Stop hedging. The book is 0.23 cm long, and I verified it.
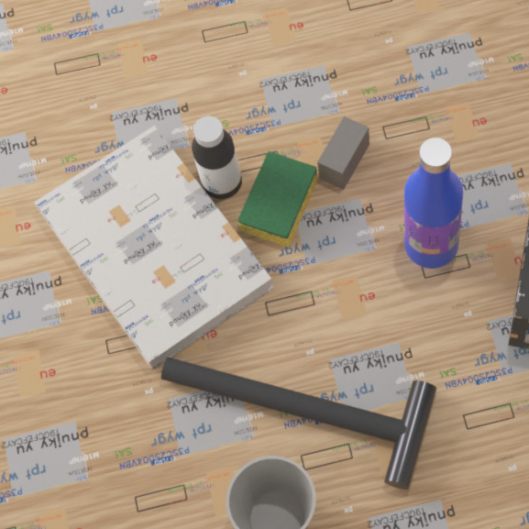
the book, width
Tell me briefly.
The book: about 0.16 m.

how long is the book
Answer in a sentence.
Roughly 0.23 m. The 0.23 cm figure must have the wrong number or unit.

